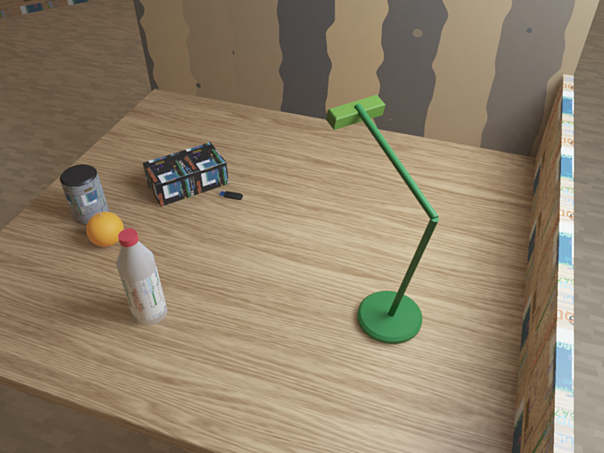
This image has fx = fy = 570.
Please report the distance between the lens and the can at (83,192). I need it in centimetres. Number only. 115.8
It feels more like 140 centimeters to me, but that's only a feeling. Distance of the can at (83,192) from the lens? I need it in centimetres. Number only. 115.8
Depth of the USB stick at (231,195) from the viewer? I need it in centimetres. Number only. 127.1
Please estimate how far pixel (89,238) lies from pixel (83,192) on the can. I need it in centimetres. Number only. 9.7
